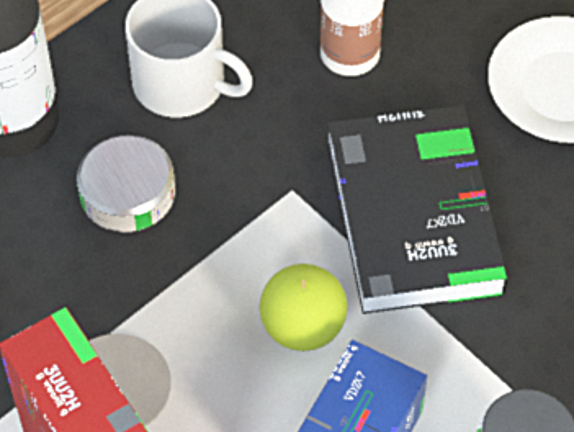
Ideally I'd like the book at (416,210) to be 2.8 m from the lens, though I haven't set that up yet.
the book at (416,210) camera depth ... 1.6 m
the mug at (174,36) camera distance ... 1.8 m
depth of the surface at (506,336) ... 1.6 m
